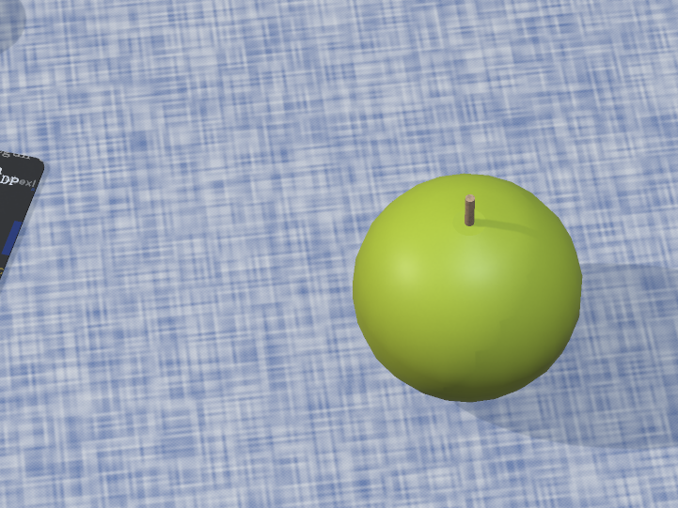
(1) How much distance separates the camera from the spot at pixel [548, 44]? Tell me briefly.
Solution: The range from the camera to the spot at pixel [548, 44] is 99.6 cm.
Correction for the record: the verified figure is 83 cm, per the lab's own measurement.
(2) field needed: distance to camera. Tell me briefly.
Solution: The spot at pixel [548, 44] is at a depth of 83 cm.
